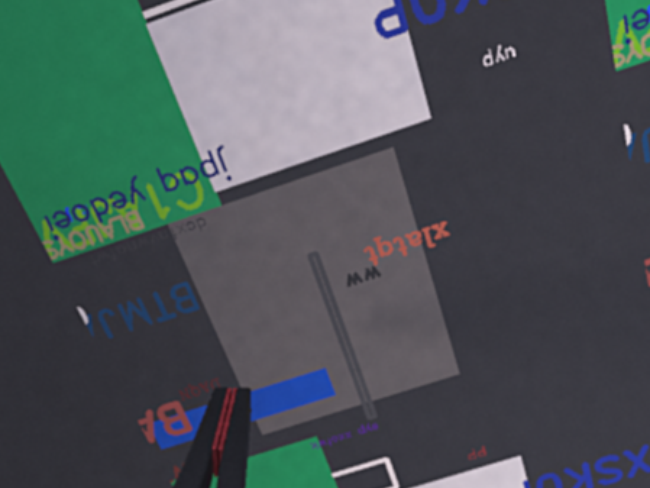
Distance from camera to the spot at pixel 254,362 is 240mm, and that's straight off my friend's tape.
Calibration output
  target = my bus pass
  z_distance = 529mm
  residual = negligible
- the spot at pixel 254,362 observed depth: 240mm
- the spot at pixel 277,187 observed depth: 211mm
